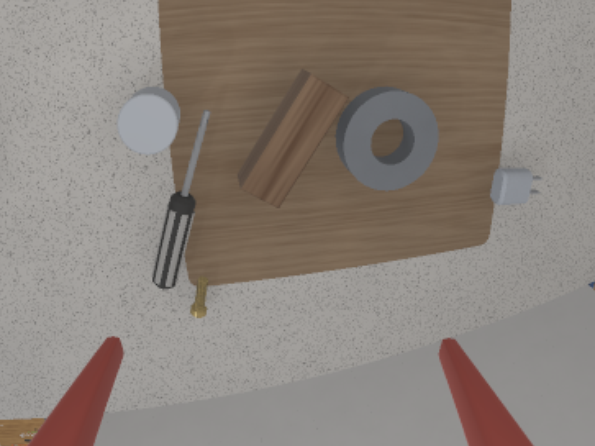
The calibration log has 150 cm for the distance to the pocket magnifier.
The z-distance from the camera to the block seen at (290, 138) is 26.7 cm.
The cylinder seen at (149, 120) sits 24.5 cm from the camera.
